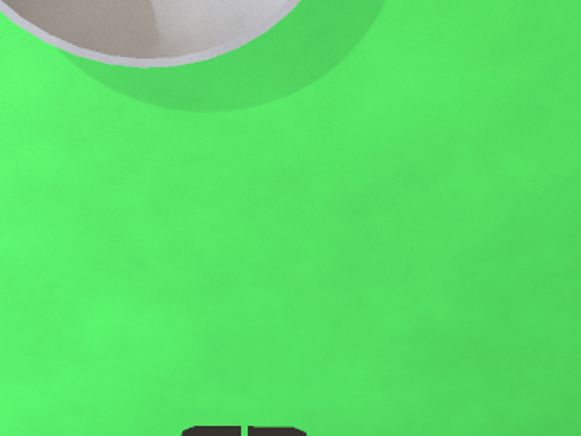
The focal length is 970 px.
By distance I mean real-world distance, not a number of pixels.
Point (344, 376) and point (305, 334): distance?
31 millimeters

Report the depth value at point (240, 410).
425 millimeters

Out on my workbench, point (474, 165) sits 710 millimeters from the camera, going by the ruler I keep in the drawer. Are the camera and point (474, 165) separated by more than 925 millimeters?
no

